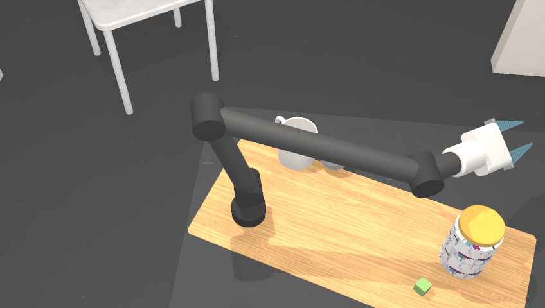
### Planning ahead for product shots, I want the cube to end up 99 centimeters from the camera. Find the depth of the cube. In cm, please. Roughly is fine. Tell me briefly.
The camera sees the cube at a depth of 107 centimeters.

